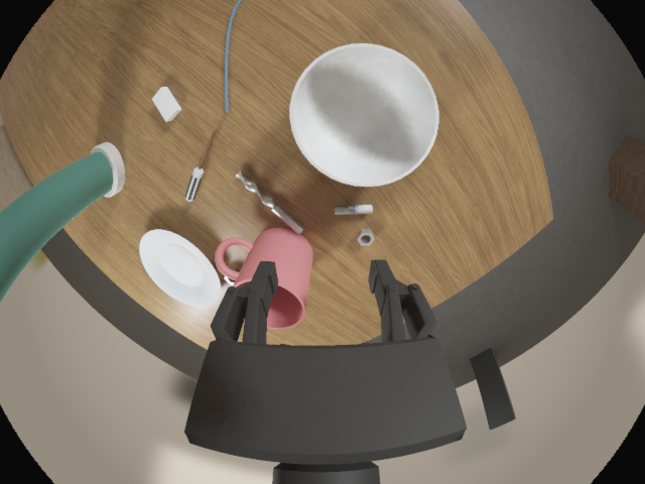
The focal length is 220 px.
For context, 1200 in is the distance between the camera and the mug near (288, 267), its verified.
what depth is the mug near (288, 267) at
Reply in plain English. It looks closer to 9.2 in, so I'd double-check that 1200 in.
